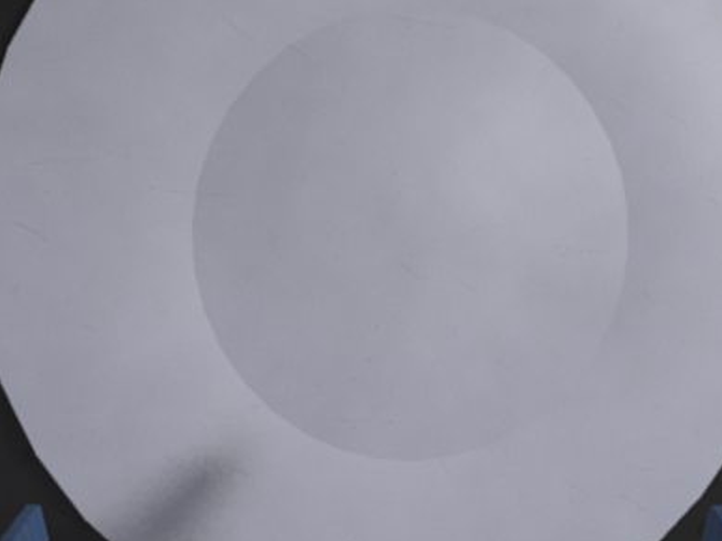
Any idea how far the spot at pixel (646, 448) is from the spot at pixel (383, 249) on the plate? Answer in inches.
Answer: 4.5 inches
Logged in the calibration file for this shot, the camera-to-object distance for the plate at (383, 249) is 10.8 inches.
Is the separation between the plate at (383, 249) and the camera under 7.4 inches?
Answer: No
